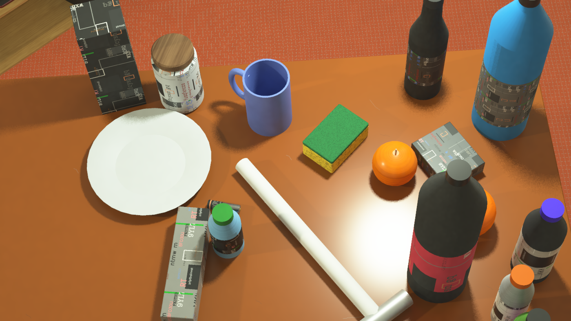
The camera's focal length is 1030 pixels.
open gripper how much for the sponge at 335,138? 0.07 m
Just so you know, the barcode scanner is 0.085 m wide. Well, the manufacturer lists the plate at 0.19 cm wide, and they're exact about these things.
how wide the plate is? I think there's been a mix-up: it looks like 0.19 m, not 0.19 cm.
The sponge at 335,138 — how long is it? 0.1 m
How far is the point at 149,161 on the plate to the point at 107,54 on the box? 0.18 m
